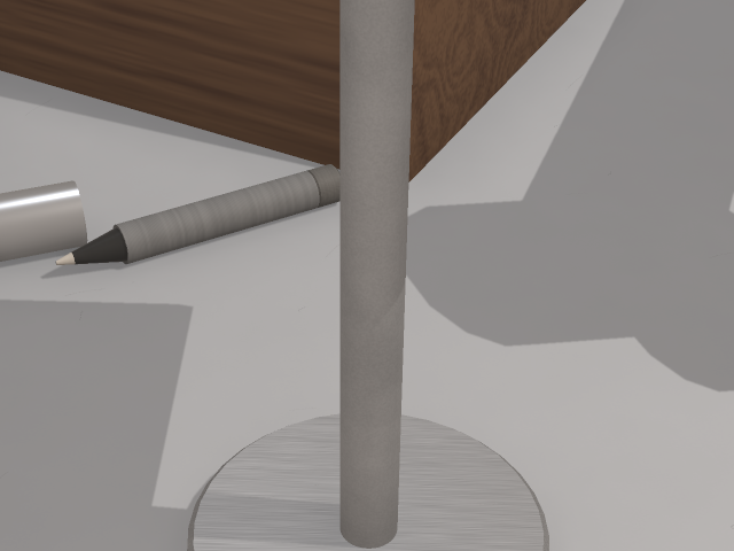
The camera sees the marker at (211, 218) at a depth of 585 mm.
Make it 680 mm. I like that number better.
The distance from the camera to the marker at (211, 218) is 585 mm.
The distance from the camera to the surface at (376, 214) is 374 mm.
